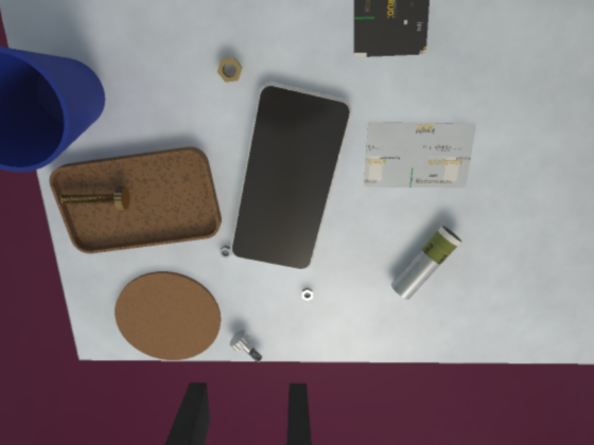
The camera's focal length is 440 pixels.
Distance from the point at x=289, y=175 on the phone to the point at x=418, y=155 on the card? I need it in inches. 4.2
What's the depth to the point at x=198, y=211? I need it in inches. 14.8
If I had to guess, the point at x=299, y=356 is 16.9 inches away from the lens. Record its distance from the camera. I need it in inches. 17.4
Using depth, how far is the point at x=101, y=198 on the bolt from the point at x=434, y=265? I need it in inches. 11.1
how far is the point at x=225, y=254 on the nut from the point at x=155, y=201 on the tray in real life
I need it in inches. 3
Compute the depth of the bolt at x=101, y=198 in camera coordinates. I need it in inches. 14.1
